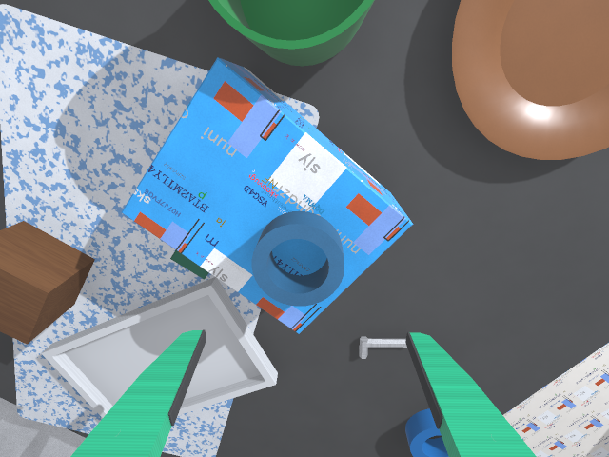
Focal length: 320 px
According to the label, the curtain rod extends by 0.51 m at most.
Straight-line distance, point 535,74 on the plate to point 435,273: 0.147 m.
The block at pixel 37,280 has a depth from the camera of 0.223 m.
